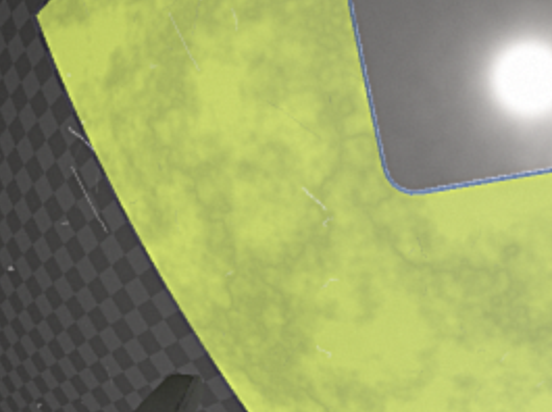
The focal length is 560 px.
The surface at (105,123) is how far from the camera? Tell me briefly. Looks like 23 cm.
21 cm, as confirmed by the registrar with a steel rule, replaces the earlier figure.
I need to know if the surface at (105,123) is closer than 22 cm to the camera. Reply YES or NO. YES
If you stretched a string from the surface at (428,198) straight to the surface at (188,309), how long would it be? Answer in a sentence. I get 10.2 cm.
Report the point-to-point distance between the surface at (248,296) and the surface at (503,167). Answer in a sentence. I get 10 cm.
